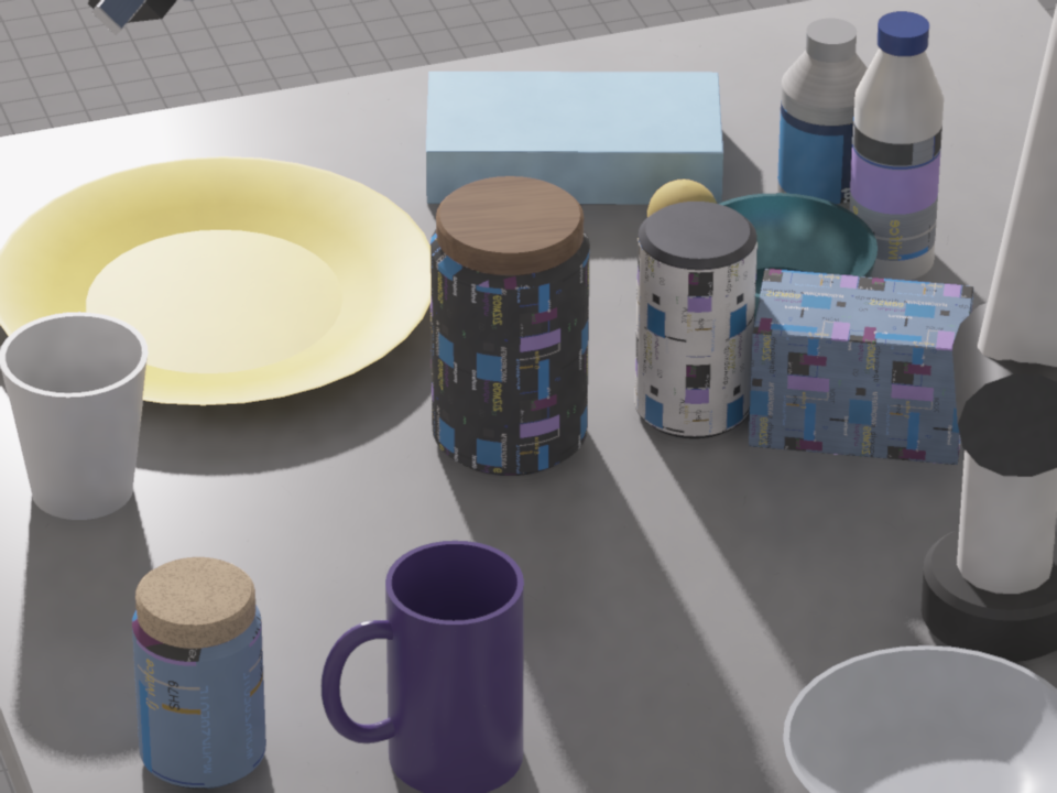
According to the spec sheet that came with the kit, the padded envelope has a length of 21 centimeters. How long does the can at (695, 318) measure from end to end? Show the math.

Distance ≈ 264.8 cm
Edge pixels: (693, 438), (698, 202)
Span in the image = √((698 - 693)² + (438 - 202)²) = 236 px
Focal length ≈ 4720 px
Physical span = distance × span in the image / focal length = 264.8 × 236 / 4720 = 13.2 cm
